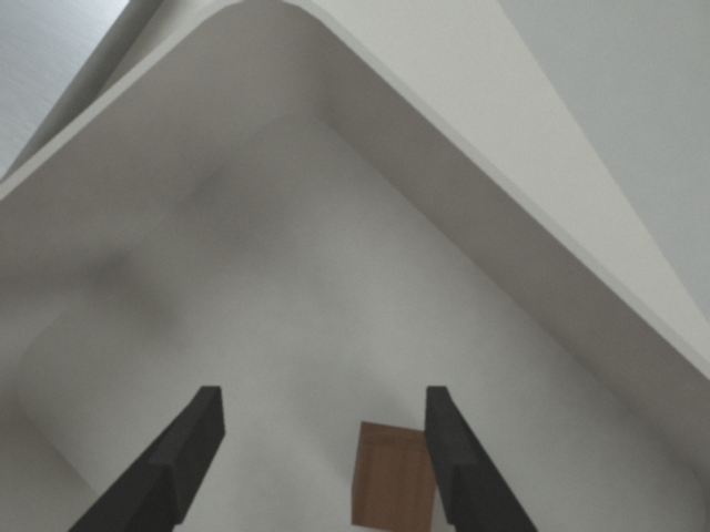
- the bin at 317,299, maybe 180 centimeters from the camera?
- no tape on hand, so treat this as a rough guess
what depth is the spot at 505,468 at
15.2 centimeters
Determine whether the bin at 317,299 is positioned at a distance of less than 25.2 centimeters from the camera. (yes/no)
Yes
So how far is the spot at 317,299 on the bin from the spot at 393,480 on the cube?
7.1 centimeters
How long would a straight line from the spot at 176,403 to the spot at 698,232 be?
140.3 centimeters
